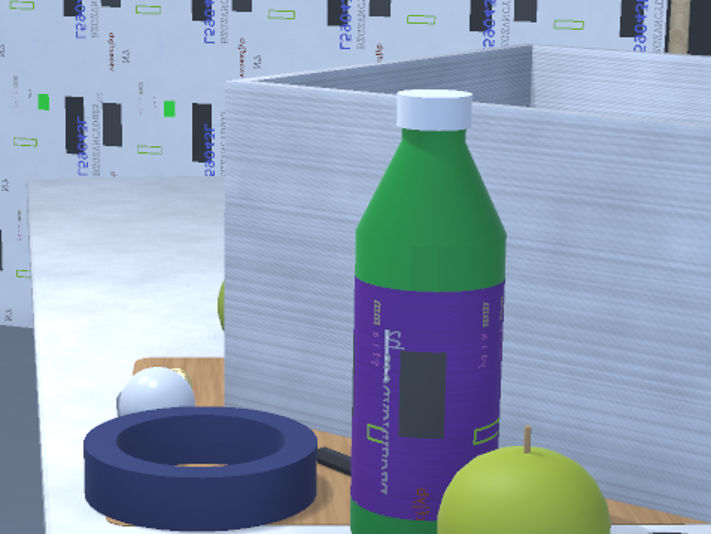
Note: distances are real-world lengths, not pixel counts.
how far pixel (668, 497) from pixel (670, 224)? around 120 mm
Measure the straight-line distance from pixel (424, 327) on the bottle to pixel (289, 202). around 189 mm
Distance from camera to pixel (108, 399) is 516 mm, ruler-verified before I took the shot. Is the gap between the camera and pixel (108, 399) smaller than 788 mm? yep
